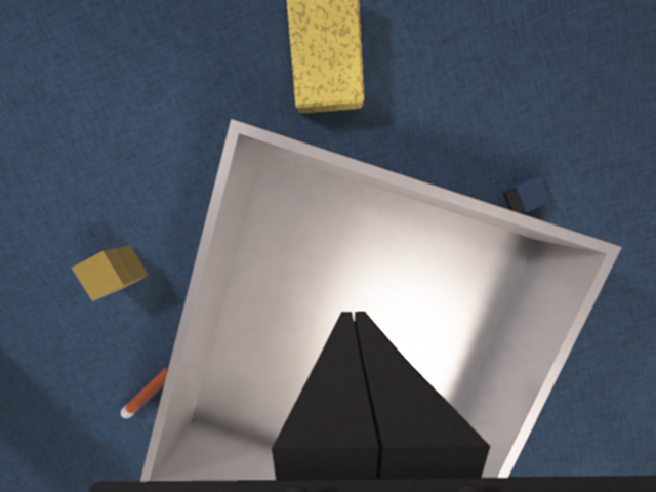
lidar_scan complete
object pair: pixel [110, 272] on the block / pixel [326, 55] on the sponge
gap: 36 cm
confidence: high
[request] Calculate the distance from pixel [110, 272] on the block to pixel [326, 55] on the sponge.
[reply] 36 cm.
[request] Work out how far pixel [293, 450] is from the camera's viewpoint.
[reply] About 8.1 cm.
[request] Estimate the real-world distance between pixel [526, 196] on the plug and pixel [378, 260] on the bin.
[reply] About 19.5 cm.
